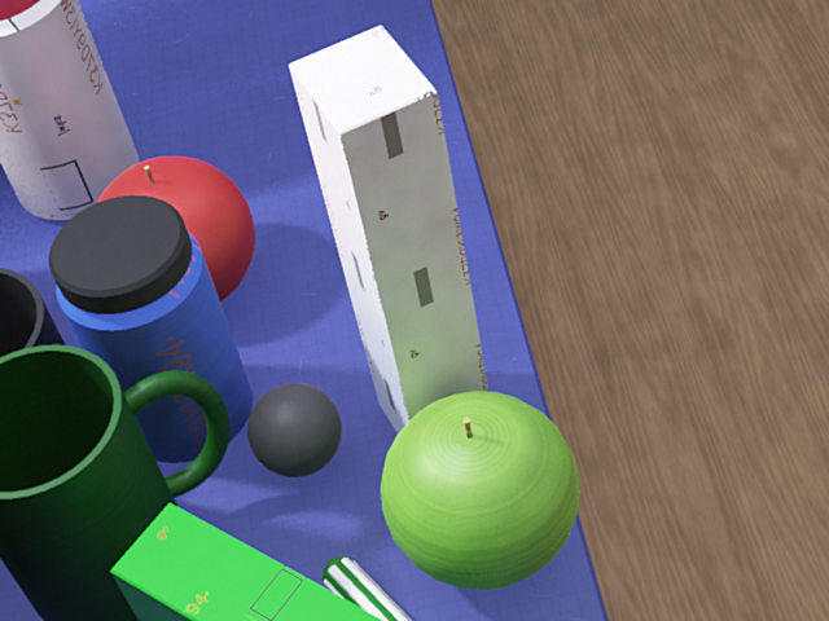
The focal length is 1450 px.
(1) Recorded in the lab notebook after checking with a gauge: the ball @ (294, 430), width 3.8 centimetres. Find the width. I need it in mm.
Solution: 38 millimeters
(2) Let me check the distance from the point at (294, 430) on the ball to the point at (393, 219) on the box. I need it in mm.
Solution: about 124 millimeters
